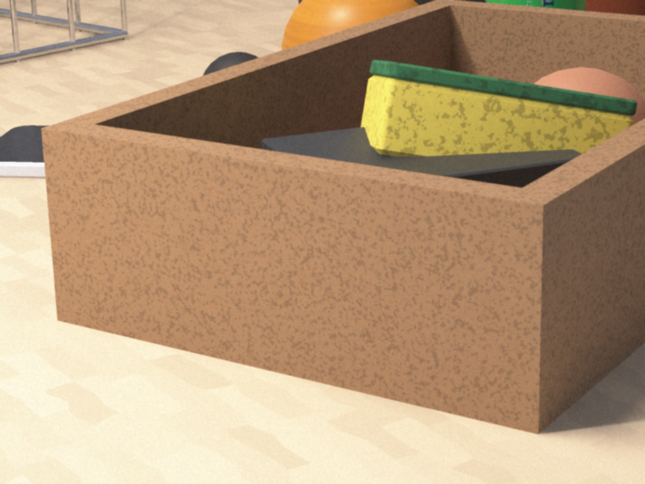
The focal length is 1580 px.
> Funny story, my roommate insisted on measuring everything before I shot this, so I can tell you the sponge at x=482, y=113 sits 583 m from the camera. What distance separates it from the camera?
About 583 mm, going by the photo. Is 583 m a typo?
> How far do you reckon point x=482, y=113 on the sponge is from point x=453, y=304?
108 mm.
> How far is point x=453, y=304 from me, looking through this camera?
499 mm.
